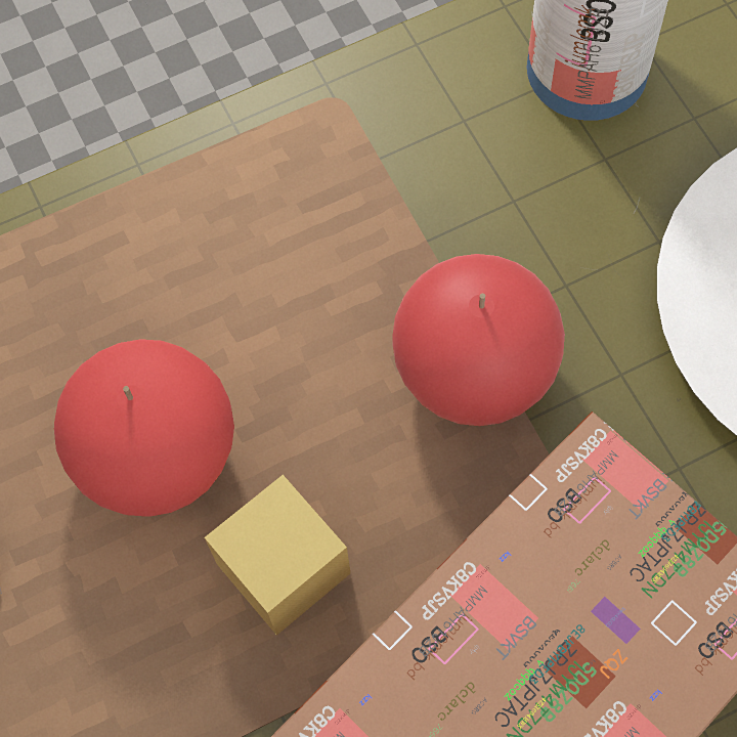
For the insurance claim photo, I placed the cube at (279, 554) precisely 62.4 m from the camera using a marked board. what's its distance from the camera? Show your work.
62.4 m can't be right, so I'll go by the picture.
Actual size ≈ 4.6 cm
Edge pixels: (237, 588), (320, 519)
Apparent size = √((320 − 237)² + (588 − 519)²) = 108 px
Focal length ≈ 1450 px
Depth = focal length × actual size ÷ apparent size = 1450 × 4.6 ÷ 108 = 61.8 cm
